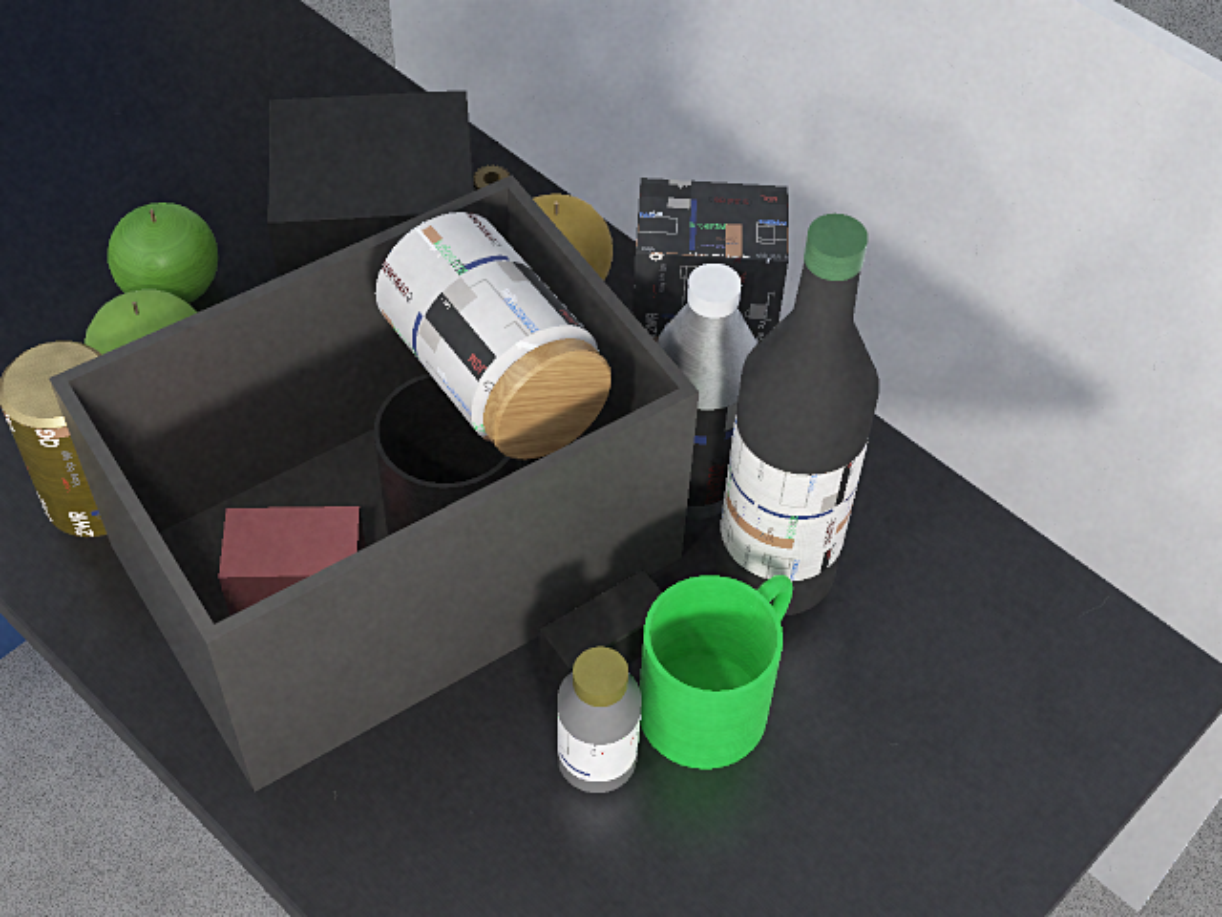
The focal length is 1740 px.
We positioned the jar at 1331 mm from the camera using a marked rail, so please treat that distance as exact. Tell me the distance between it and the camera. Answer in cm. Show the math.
Distance from the camera: about 133.1 cm (your figure)
So the depth is 133.1 cm.
